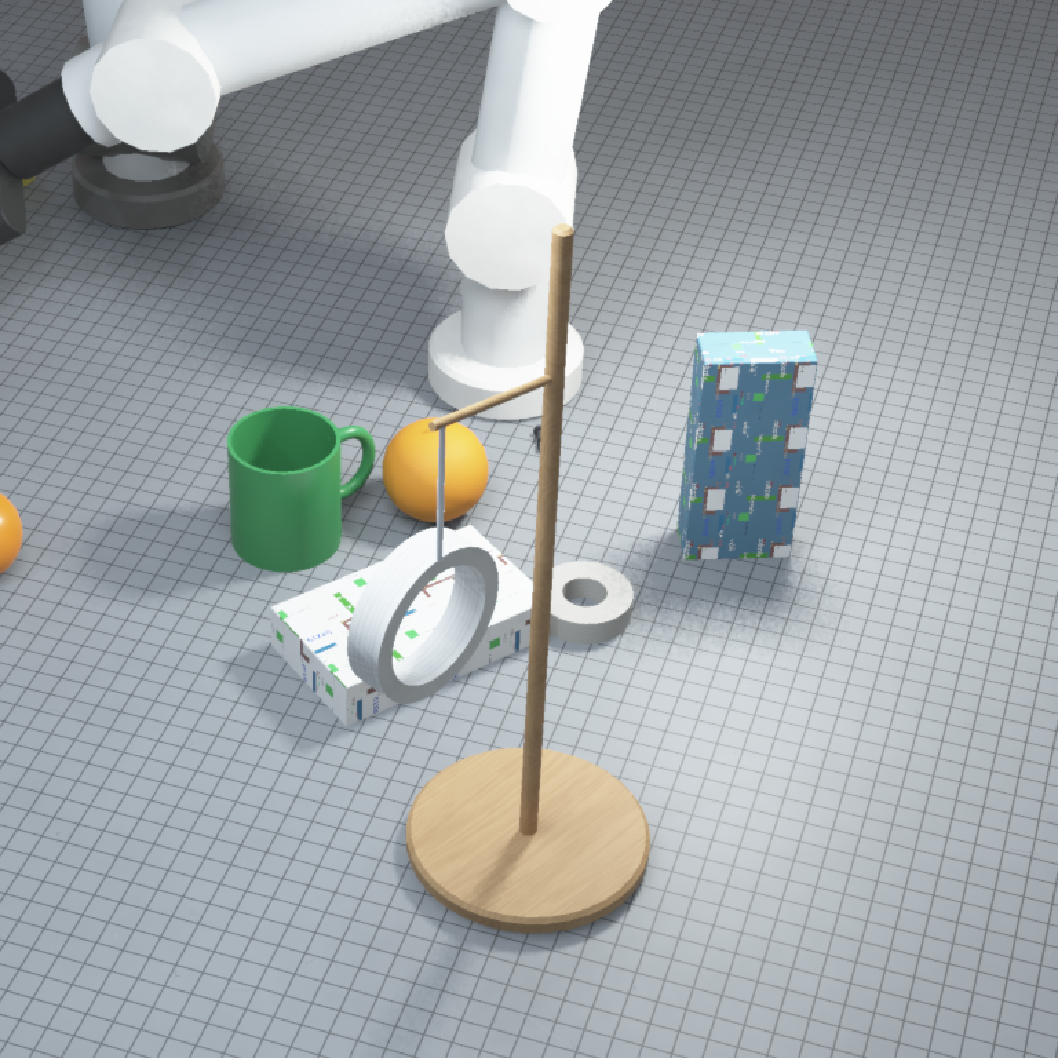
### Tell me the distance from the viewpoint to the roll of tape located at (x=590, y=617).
1.71 m

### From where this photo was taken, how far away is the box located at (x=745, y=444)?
1.72 m

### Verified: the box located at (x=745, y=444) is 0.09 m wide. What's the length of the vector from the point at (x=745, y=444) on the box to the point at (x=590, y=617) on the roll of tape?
0.17 m

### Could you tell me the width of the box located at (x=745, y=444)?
0.09 m

